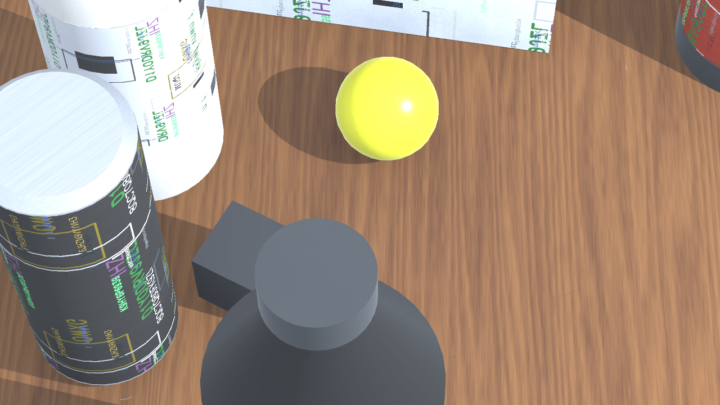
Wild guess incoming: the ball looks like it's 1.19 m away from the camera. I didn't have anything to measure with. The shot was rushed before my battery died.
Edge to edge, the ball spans 0.04 m.
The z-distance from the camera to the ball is 0.65 m.
